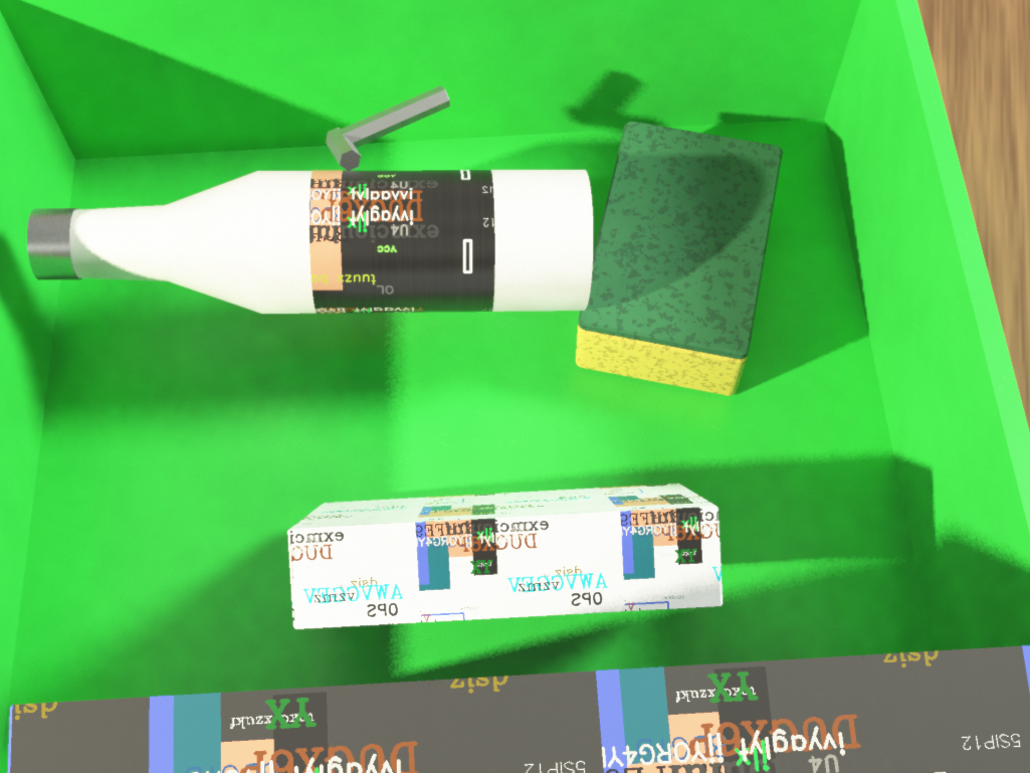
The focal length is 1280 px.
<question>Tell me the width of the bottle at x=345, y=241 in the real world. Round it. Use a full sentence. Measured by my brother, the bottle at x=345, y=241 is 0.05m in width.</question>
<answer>For the bottle at x=345, y=241, the width is 0.05m.</answer>
